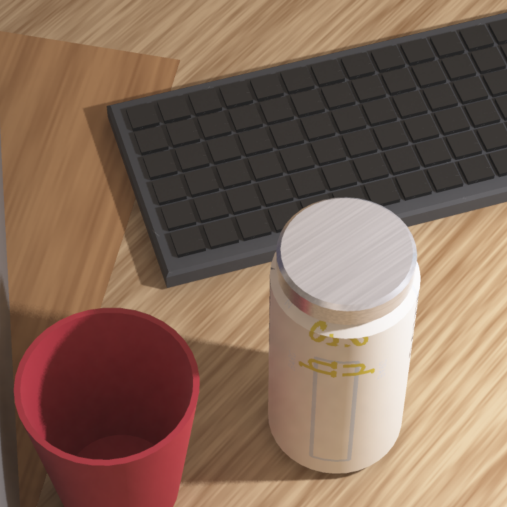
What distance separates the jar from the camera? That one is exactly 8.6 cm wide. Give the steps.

Real size = 8.6 cm (as stated)
Edge pixels: (269, 332), (412, 338)
Size in the image = √((412 − 269)² + (338 − 332)²) = 143 px
Focal length ≈ 1750 px
Distance from the camera = focal length × real size ÷ size in the image = 1750 × 8.6 ÷ 143 = 105.2 cm
